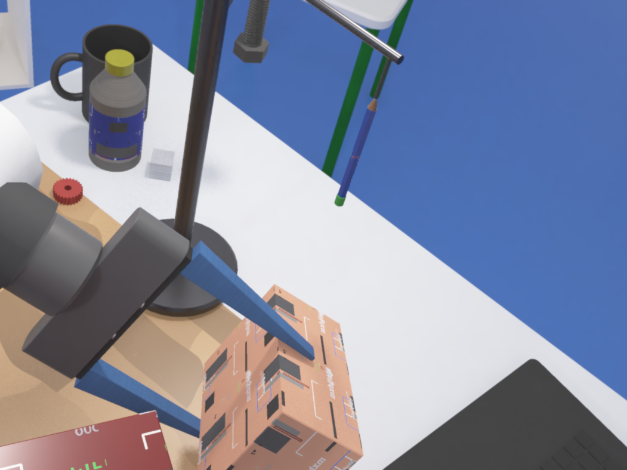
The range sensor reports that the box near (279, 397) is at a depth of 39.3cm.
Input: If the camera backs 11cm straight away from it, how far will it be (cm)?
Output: That comes to 50.3cm.
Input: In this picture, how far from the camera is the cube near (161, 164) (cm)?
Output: The camera is 67.2cm from the cube near (161, 164).
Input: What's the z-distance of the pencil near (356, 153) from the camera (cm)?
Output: The camera is 41cm from the pencil near (356, 153).
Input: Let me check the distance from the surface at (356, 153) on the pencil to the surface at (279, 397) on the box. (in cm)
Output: Straight line: 12.9cm.
